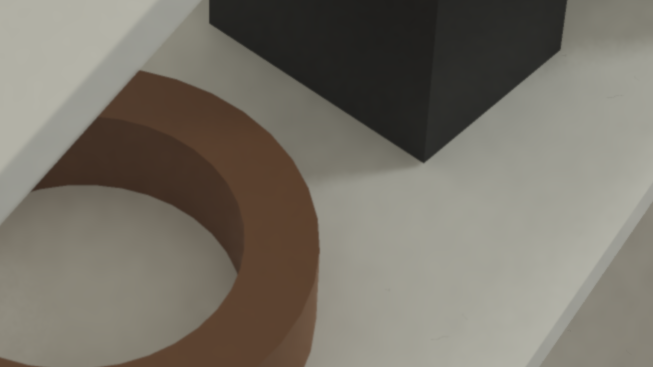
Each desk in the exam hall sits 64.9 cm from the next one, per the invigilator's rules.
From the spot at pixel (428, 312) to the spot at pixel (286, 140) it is 6.3 cm.
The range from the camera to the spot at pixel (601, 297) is 82.6 cm.
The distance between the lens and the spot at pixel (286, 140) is 69.3 cm.
